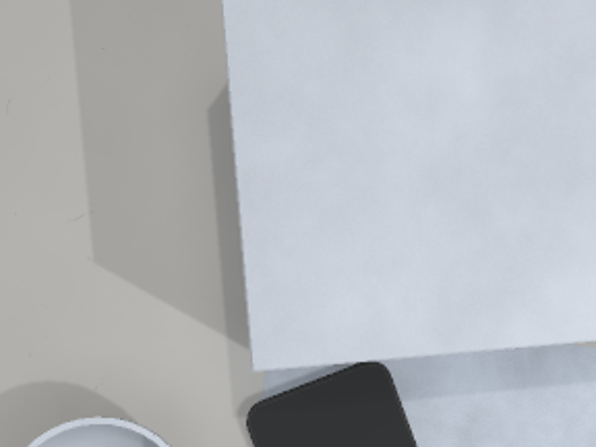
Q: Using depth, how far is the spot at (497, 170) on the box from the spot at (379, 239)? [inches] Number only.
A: 2.2
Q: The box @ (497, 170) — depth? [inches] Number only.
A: 11
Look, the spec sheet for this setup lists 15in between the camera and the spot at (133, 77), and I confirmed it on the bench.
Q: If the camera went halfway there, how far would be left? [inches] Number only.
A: 7.5
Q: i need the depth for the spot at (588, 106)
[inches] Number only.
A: 11.4
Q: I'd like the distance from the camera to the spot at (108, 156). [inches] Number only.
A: 14.8
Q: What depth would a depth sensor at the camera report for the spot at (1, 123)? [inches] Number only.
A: 14.8
